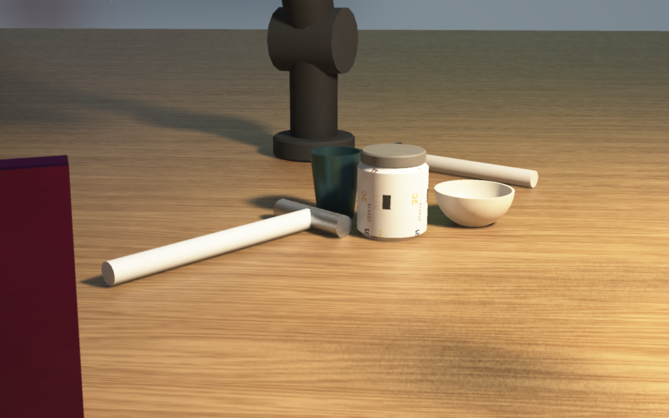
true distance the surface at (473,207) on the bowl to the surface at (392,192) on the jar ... 11 centimeters
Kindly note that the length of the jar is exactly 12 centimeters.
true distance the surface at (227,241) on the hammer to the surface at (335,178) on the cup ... 19 centimeters
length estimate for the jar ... 12 centimeters
